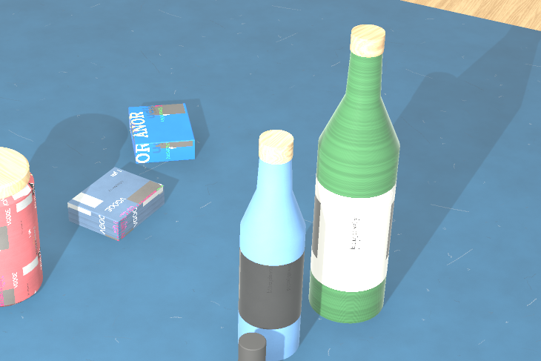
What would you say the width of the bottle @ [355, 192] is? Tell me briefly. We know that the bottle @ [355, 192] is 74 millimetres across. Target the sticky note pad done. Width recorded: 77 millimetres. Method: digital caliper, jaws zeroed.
74 millimetres
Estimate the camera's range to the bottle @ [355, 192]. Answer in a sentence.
It's 1184 millimetres away.
